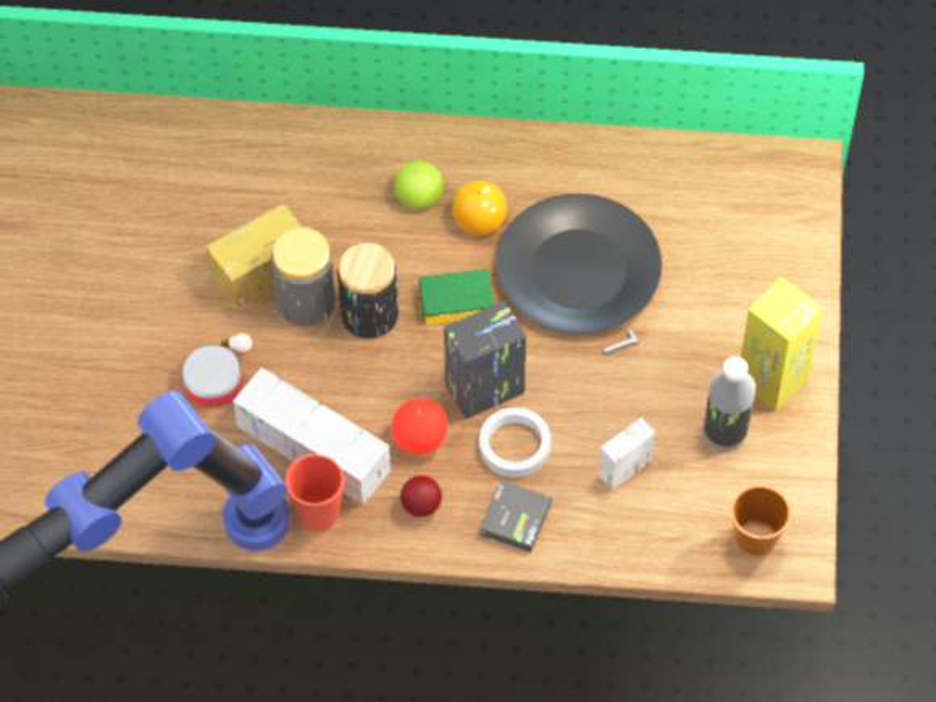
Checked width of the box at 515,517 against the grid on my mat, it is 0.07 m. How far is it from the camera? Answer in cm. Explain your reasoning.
Physical size ≈ 7.0 cm (given)
Edges: (489, 505), (541, 526)
Apparent size = √((541 − 489)² + (526 − 505)²) = 56 px
Focal length ≈ 2750 px
Depth = focal length × physical size / apparent size = 2750 × 7.0 / 56 = 343.8 cm
